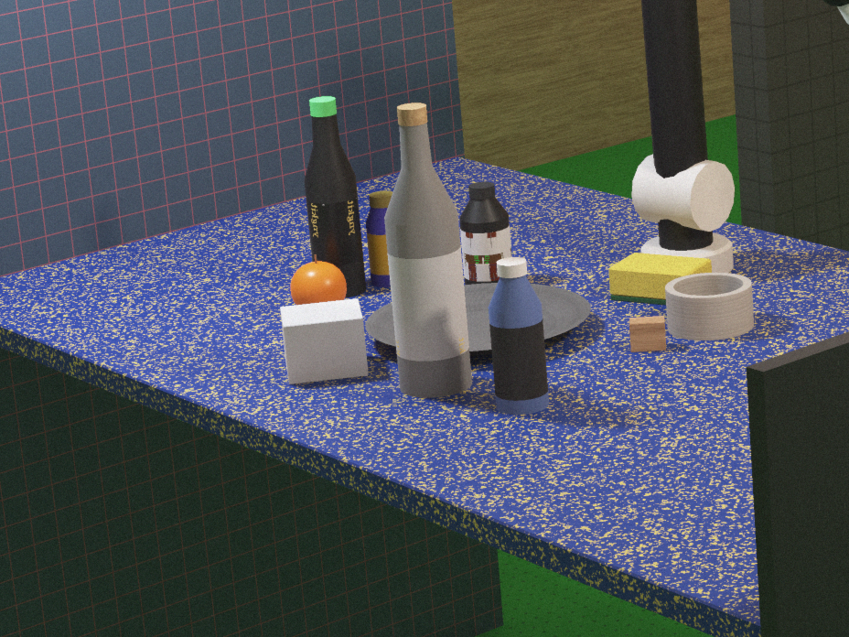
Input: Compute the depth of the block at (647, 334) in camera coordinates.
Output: The depth is 3.09 m.
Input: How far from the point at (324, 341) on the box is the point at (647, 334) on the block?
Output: About 0.34 m apart.
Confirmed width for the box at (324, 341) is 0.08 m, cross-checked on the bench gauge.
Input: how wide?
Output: I'll go with the given 0.08 m.
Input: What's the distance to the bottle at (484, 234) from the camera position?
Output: It's 3.09 m away.
